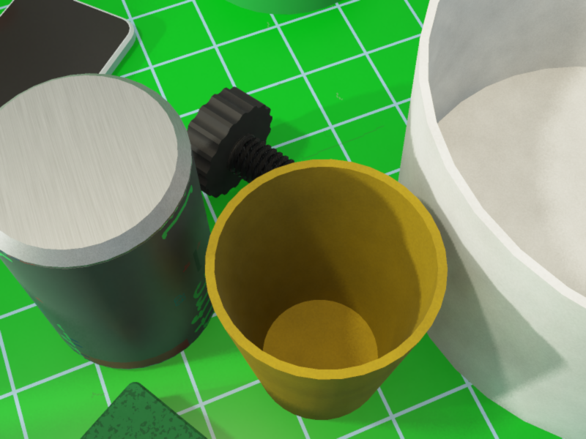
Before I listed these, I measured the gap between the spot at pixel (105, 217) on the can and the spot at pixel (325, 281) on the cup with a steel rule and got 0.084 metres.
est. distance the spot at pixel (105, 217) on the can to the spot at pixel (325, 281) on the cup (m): 0.084
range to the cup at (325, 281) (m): 0.244
